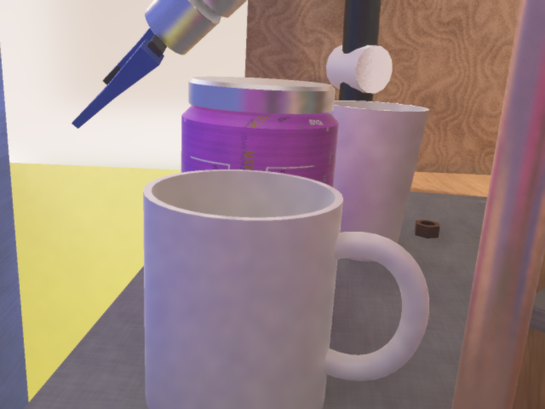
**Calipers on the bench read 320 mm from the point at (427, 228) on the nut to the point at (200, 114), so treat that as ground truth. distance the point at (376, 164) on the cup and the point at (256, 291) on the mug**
Approx. 262 mm.

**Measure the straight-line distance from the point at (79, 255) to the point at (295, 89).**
Approx. 3396 mm.

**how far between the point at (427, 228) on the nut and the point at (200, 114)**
320 mm.

